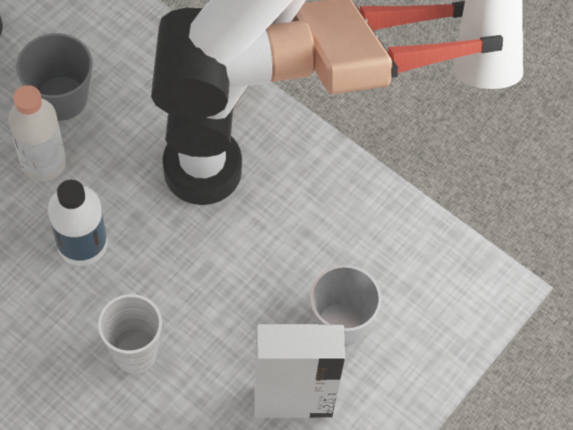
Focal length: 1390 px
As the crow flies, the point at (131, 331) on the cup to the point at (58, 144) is 24 cm.
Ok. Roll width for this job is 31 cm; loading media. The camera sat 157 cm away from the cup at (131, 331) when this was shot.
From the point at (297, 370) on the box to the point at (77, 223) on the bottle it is 31 cm.
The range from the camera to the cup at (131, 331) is 157 cm.
